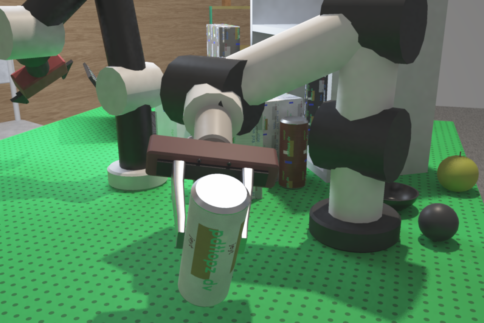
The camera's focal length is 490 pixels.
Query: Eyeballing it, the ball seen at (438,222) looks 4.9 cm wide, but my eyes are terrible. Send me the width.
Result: Approximately 5.5 cm.
